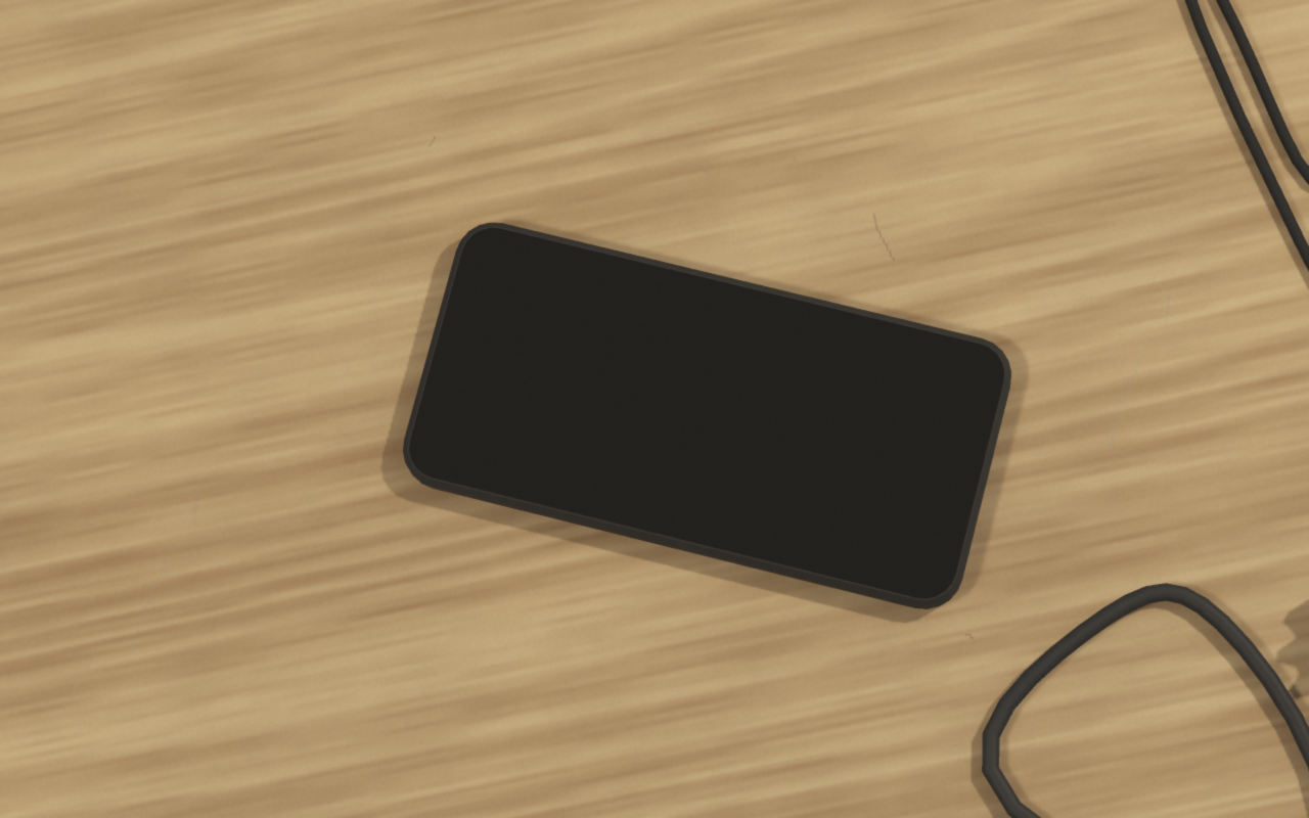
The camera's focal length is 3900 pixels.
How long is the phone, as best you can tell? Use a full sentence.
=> Along its longest axis, the phone measures 6.2 in.
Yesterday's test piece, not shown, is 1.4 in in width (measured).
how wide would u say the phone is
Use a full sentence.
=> The true width of the phone is 3 in.
